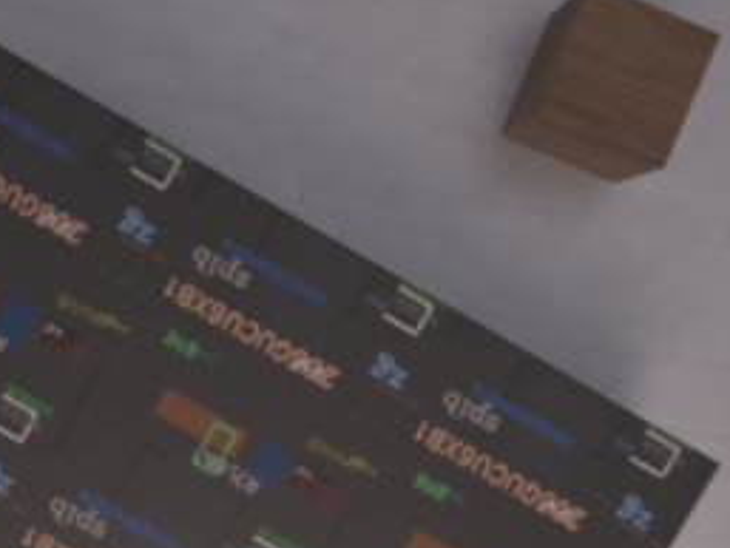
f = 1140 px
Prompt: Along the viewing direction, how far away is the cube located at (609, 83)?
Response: 280 mm

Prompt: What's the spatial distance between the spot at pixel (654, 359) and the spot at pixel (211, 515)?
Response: 134 mm

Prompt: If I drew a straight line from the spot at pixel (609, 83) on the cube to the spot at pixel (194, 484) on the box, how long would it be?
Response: 133 mm

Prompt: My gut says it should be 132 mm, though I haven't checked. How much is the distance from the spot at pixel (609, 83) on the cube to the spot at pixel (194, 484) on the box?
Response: 133 mm

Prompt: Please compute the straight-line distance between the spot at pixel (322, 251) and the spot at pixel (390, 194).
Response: 62 mm

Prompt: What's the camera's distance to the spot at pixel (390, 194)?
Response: 306 mm

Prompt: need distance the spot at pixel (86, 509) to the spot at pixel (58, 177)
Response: 72 mm

